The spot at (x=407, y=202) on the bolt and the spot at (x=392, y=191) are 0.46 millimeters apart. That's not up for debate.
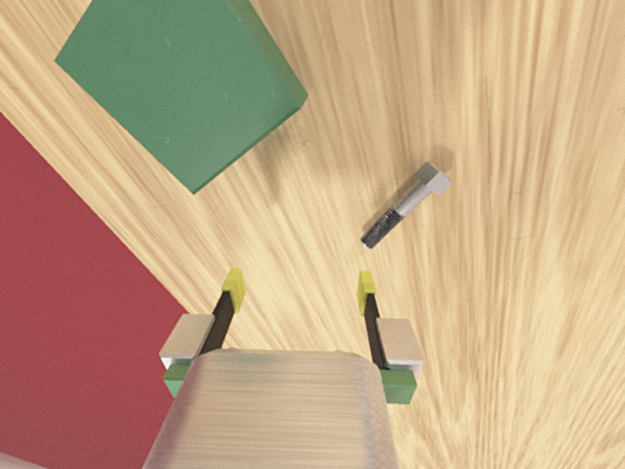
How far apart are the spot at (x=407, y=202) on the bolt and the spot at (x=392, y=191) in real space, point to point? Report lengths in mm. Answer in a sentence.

That 0.46 millimeters doesn't fit this picture. I'd estimate 16 millimeters.

